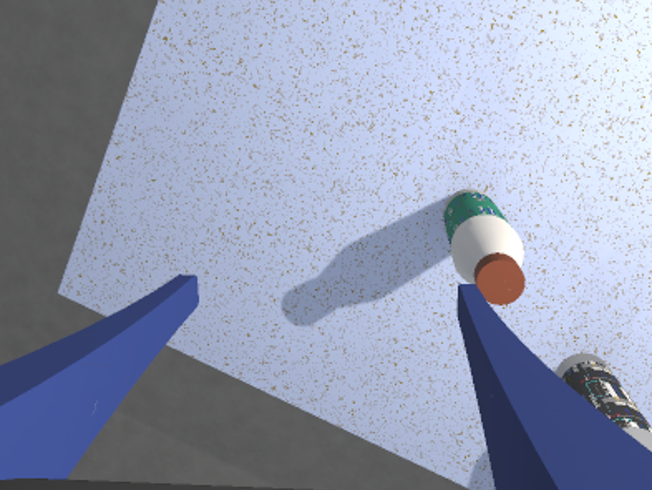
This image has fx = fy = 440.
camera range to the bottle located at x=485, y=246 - 0.28m
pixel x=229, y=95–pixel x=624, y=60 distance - 0.37m
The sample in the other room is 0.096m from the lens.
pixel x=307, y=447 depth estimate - 1.45m
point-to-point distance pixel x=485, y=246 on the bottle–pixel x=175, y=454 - 1.52m
